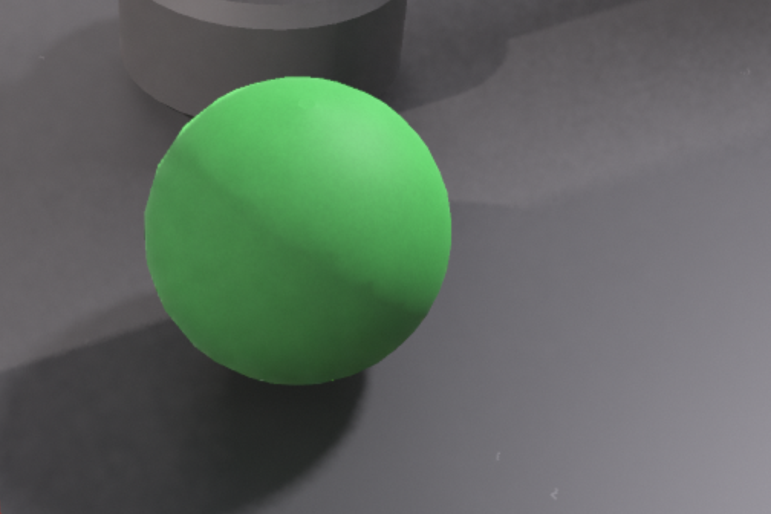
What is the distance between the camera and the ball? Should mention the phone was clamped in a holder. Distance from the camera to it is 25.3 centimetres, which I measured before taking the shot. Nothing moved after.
25.3 centimetres
